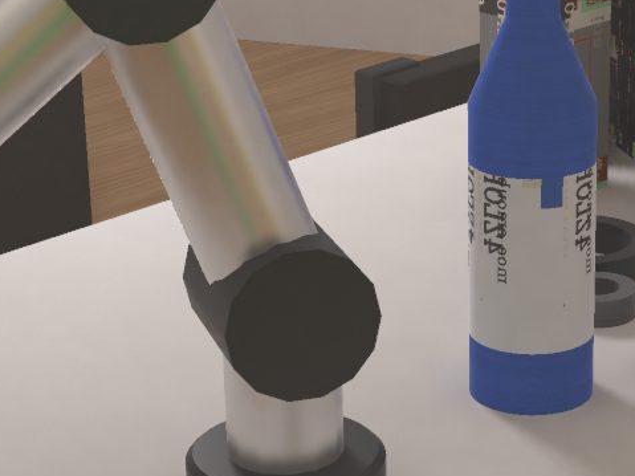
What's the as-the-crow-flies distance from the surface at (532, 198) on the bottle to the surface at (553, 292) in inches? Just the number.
2.4
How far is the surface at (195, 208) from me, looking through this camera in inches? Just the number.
41.8
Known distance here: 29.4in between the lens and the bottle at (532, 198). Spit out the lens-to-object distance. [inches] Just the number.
29.4
